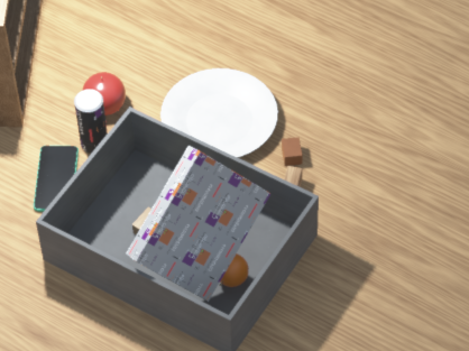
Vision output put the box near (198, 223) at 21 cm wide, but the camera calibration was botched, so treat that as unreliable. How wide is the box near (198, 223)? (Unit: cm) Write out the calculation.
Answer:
Distance ≈ 303.9 cm
Opposite edges: (157, 200), (238, 247)
Size in pixels = sqrt((238 - 157)^2 + (247 - 200)^2) = 94 px
Focal length ≈ 1760 px
Actual size = distance * size in pixels / focal length = 303.9 * 94 / 1760 = 16.2 cm
